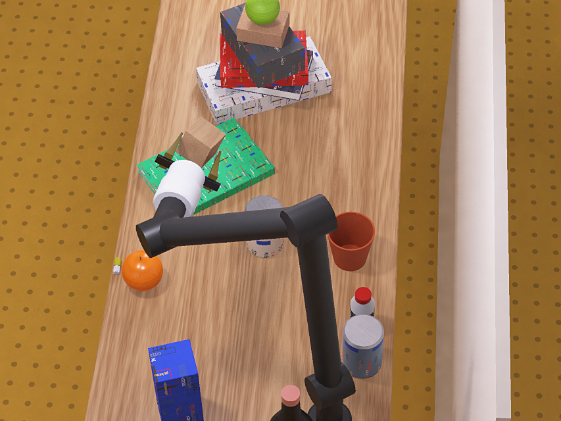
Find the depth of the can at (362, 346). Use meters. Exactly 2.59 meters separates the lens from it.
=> 2.59
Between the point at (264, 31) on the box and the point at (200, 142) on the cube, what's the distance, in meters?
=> 0.42
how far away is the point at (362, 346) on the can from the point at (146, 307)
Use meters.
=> 0.45
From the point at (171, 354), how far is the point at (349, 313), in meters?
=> 0.42
